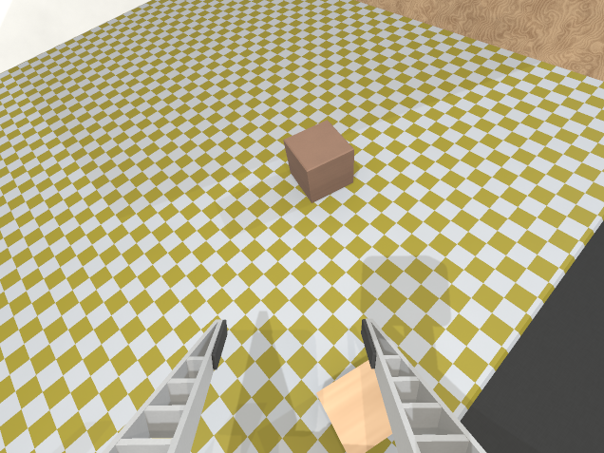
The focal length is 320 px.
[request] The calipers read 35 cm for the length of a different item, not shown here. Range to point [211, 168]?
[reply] 26.4 cm
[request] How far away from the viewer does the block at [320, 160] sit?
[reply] 20.6 cm
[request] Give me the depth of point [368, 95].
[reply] 29 cm
